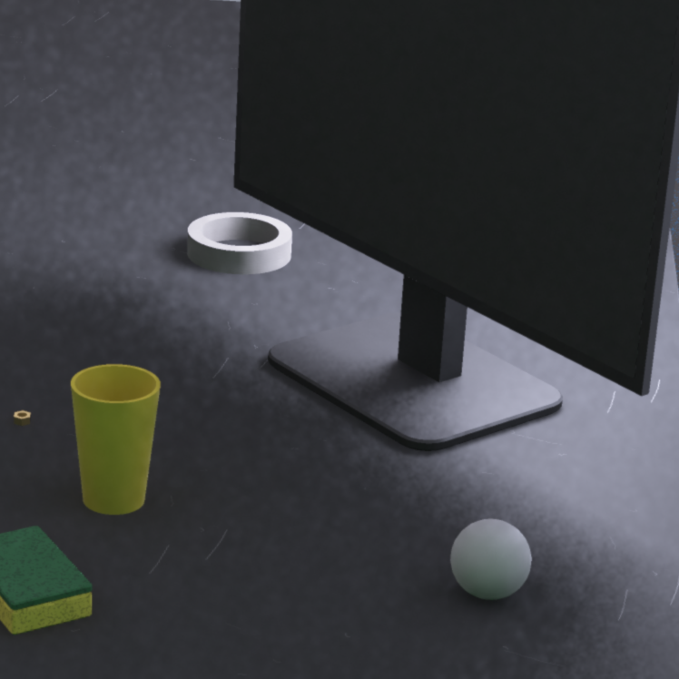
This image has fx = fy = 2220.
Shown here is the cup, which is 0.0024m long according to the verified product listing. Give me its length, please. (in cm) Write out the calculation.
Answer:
0.0024m can't be right, so I'll go by the picture.
Depth ~ 167.7 cm
Edge pixels: (115, 364), (115, 514)
Apparent size = 514 - 364 = 150 px
True size = depth * apparent size / focal length = 167.7 * 150 / 2220 = 11.3 cm
